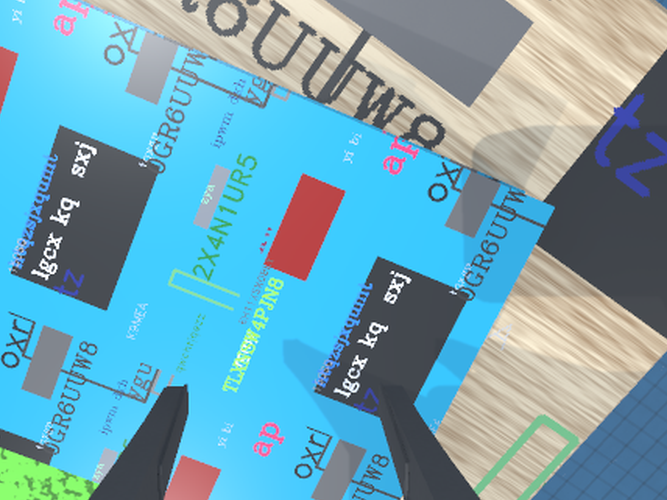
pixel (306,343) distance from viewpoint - 0.212 meters
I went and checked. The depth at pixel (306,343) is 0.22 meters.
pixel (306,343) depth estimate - 0.22 meters
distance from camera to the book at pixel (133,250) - 0.209 meters
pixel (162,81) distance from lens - 0.196 meters
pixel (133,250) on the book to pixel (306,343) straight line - 0.063 meters
